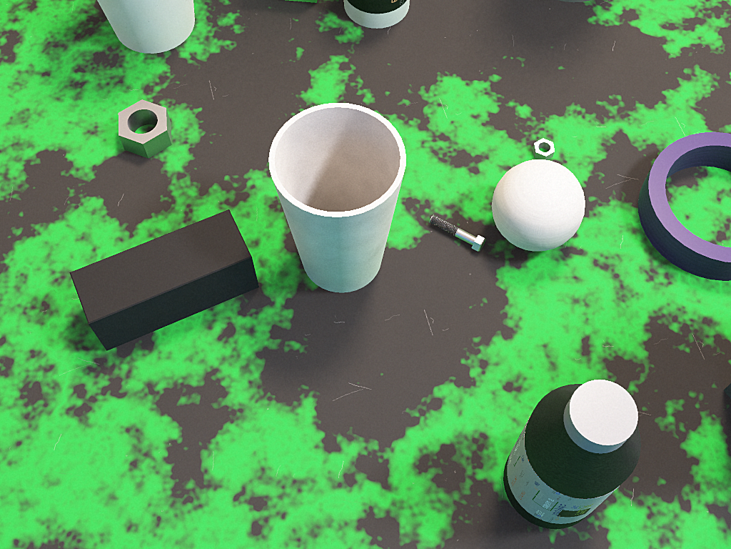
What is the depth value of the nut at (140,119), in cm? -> 60.2cm
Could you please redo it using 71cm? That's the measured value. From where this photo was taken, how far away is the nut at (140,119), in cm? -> 71cm
